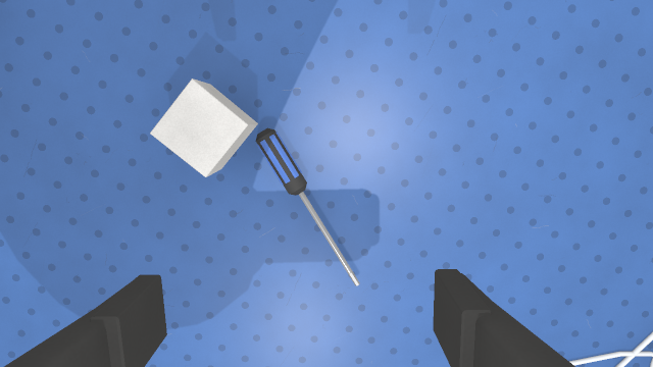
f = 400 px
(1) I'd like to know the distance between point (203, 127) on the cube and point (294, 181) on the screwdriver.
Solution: around 0.061 m
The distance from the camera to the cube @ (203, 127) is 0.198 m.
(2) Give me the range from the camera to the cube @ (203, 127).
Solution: 0.198 m
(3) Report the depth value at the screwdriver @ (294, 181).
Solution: around 0.225 m
